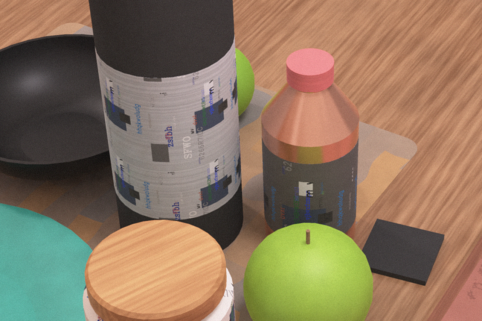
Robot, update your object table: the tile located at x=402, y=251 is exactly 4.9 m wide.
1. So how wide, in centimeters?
It looks closer to 4.9 cm, so I'd double-check that 4.9 m.
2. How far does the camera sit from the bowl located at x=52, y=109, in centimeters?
About 93.5 cm.
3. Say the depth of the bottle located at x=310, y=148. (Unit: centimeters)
About 73.6 cm.
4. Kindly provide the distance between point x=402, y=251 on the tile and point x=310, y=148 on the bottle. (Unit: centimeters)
About 11.2 cm.
